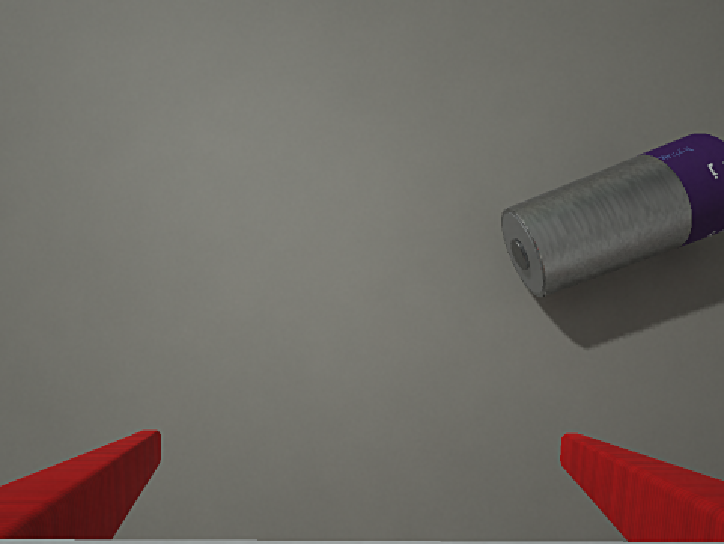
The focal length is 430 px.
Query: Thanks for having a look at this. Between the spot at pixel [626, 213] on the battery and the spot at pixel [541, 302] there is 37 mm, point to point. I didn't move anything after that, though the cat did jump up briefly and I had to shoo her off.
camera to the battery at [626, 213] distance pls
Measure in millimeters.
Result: ~119 mm
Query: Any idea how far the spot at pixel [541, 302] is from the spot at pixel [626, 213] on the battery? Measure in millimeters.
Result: 37 mm
